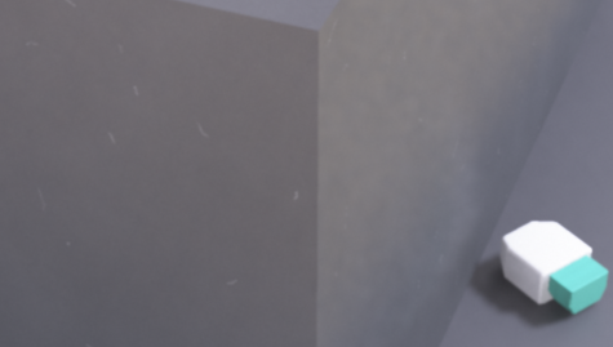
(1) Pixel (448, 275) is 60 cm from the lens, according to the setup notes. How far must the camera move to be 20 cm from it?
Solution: 40 cm
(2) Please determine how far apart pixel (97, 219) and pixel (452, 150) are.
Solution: 13.9 cm
